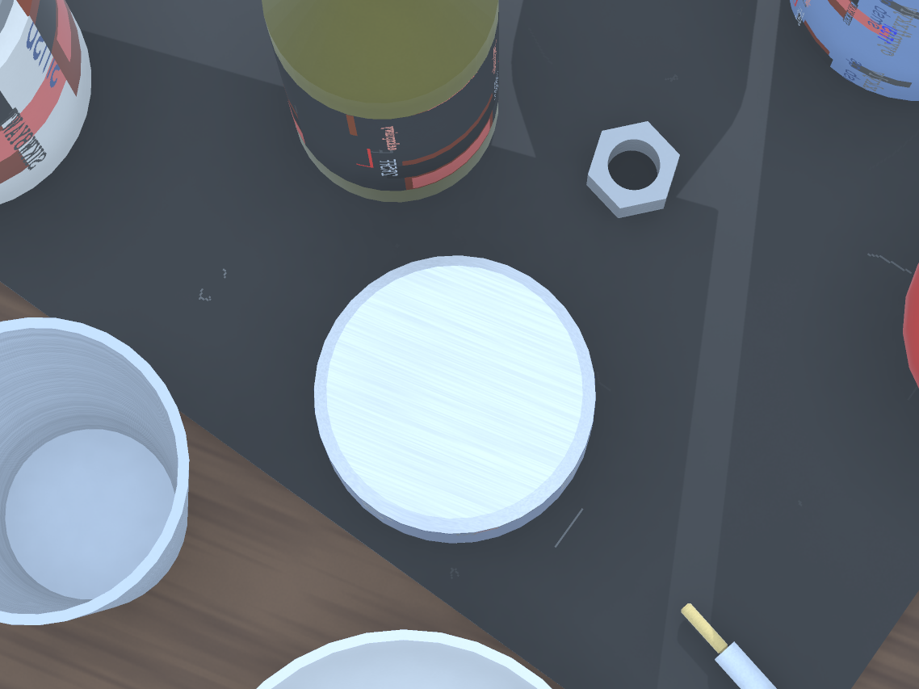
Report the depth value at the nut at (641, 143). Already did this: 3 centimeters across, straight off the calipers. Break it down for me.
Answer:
Actual span = 3.0 cm (given)
Endpoints: (594, 157), (671, 181)
Span in the image = √((671 − 594)² + (181 − 157)²) = 81 px
Focal length ≈ 2570 px
Distance = focal length × actual span ÷ span in the image = 2570 × 3.0 ÷ 81 = 95.2 cm
